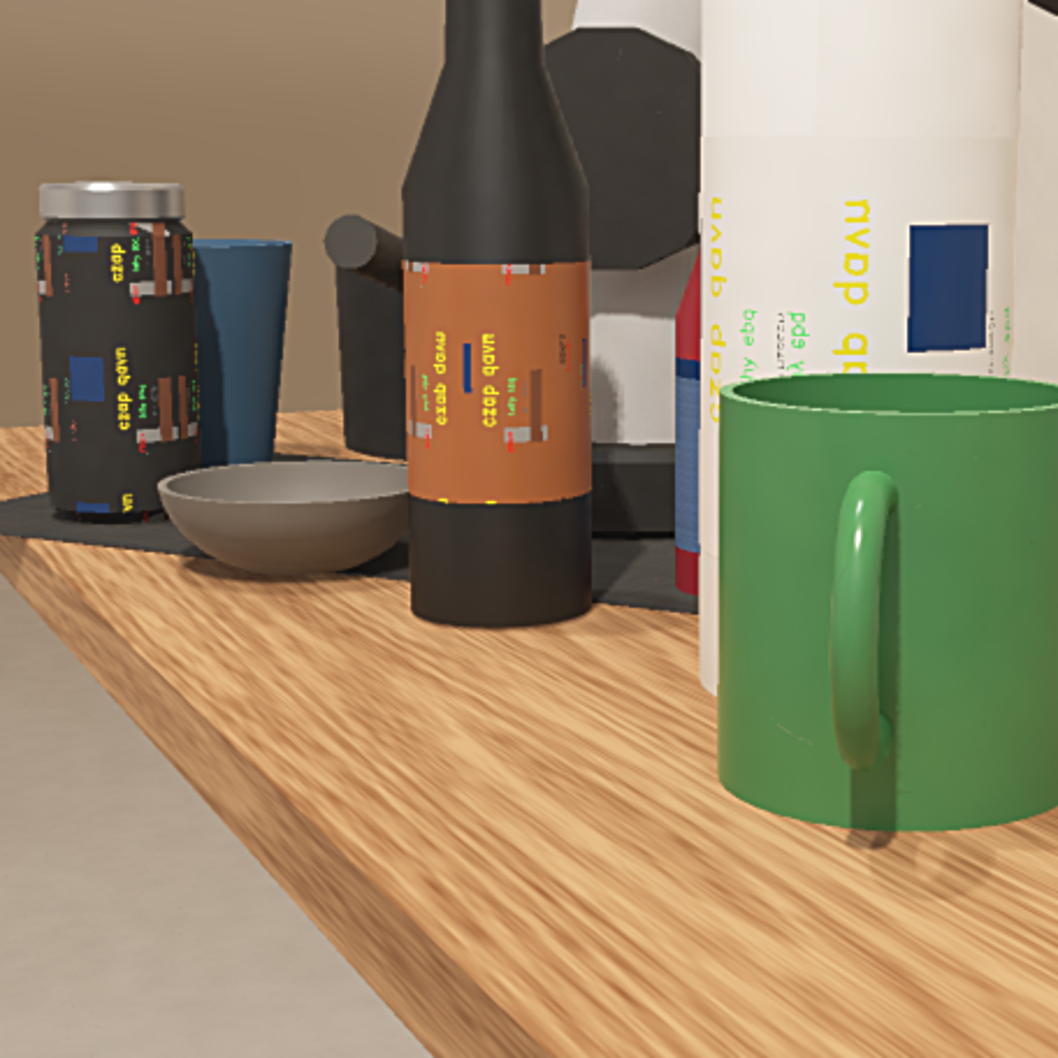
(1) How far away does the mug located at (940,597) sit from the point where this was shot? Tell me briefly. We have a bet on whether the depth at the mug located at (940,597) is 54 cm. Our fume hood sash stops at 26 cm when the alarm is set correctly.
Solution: In camera coordinates, the mug located at (940,597) has a depth of 45.2 cm.
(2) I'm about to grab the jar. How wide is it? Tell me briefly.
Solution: Width-wise, the jar comes in at 5.9 cm.
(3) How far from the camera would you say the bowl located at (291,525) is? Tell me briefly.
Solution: The camera is separated from the bowl located at (291,525) by 70.3 cm.
